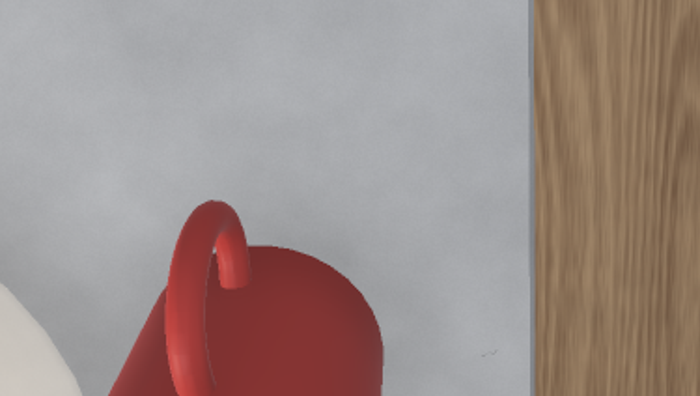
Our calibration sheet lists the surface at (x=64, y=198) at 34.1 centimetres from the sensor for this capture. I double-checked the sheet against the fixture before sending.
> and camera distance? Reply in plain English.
According to the information above, 34.1 centimetres.
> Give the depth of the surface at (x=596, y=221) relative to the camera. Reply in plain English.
Depth: 108.4 centimetres.
